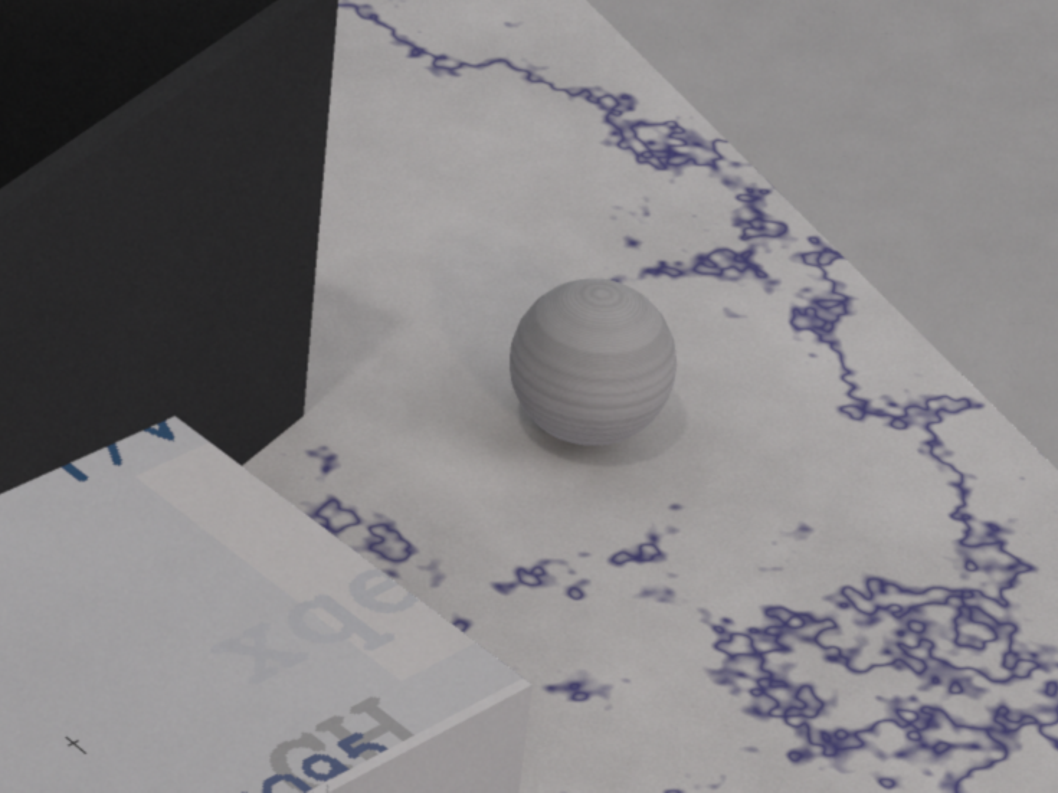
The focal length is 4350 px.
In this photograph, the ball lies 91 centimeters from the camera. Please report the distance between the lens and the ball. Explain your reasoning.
Depth = 91.0 cm, as given
No estimate is needed, so the answer is 91.0 cm.
